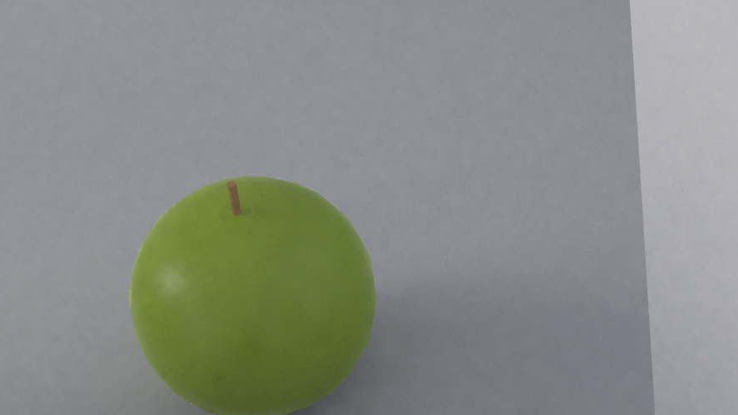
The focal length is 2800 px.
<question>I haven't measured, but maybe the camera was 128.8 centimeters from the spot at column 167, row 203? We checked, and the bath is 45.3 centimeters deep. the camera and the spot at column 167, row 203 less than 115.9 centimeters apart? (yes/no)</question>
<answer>yes</answer>
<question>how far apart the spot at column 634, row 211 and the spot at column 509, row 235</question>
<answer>around 3.7 centimeters</answer>
